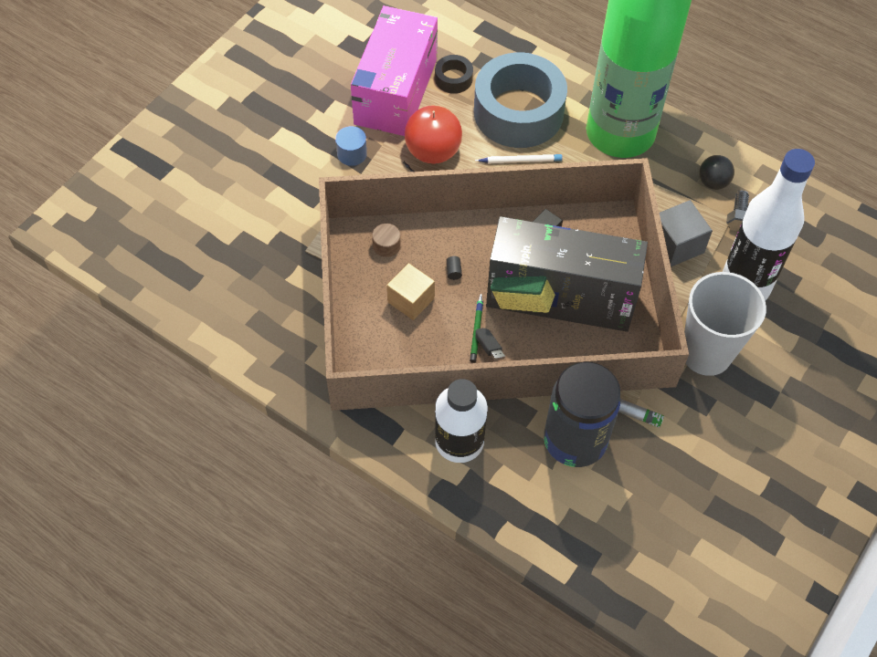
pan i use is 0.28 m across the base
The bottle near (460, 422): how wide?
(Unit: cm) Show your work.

Depth ≈ 120.5 cm
Edge pixels: (435, 419), (485, 422)
Apparent span = √((485 - 435)² + (422 - 419)²) = 50 px
Focal length ≈ 1190 px
Physical span = depth × apparent span / focal length = 120.5 × 50 / 1190 = 5.1 cm
